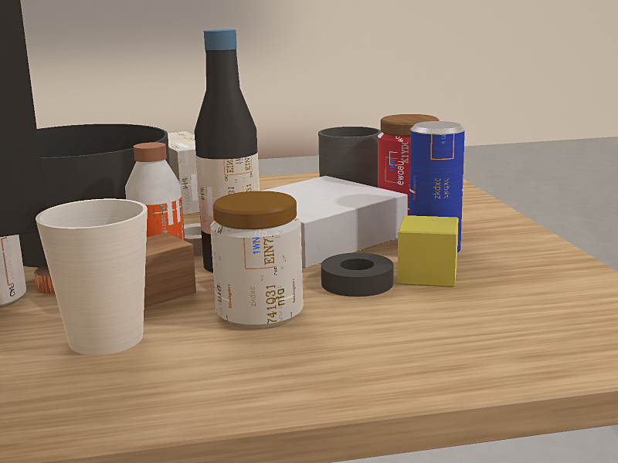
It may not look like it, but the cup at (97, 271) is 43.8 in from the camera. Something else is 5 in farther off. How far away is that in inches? 48.8 in
